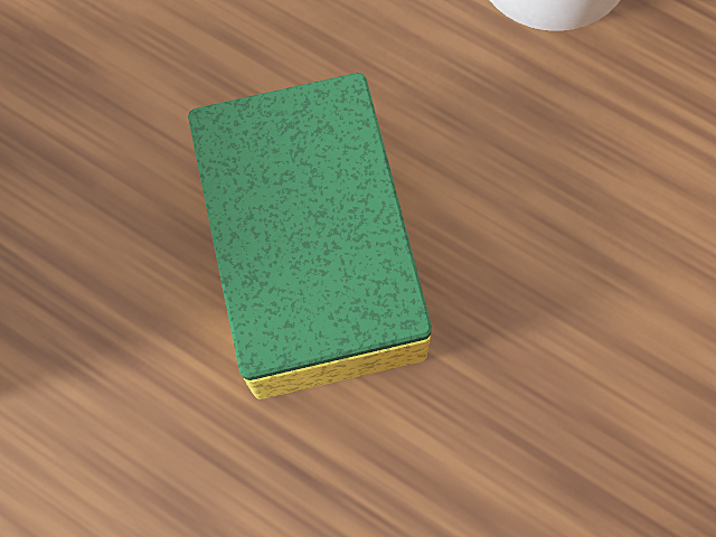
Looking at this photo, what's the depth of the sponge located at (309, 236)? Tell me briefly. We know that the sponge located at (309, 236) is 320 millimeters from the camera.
320 millimeters, going by the figure you gave.
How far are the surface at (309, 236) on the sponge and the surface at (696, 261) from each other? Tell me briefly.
I get 134 millimeters.
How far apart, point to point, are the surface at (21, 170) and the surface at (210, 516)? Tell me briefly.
Straight line: 140 millimeters.
